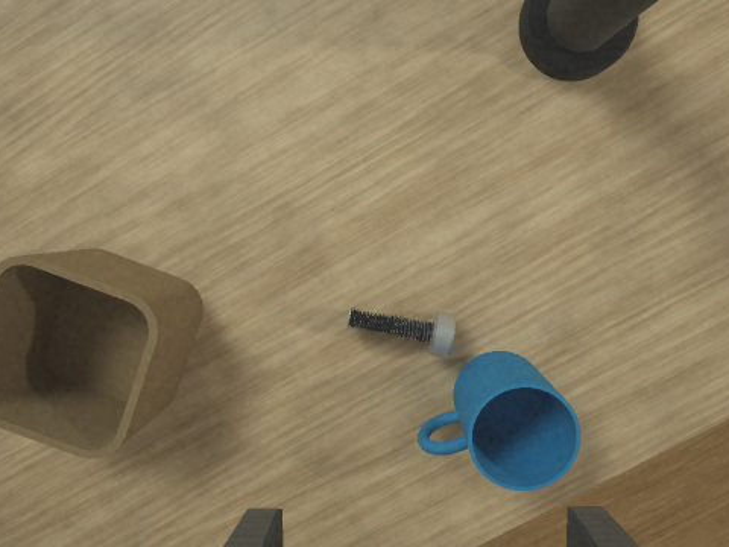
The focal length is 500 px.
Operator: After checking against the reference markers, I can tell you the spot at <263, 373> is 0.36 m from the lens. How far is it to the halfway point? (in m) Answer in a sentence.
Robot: It works out to 0.18 metres.
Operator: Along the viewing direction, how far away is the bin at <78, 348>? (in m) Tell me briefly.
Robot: 0.363 metres from the camera.
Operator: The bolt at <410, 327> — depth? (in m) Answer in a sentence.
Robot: It's 0.329 metres away.
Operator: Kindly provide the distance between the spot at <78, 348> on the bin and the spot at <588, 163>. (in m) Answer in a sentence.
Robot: It comes to 0.375 metres.
